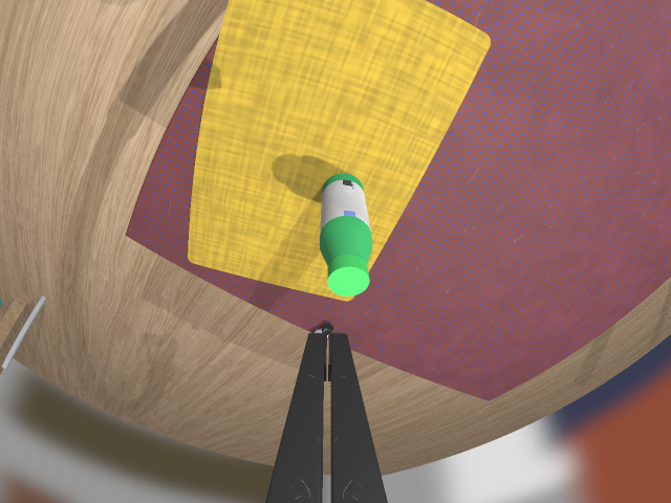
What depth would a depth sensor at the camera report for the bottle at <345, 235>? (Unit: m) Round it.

0.24

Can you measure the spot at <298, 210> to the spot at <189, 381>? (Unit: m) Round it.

2.34

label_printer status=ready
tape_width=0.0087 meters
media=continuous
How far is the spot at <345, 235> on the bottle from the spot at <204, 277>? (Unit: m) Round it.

0.25

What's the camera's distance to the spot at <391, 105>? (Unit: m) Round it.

0.27

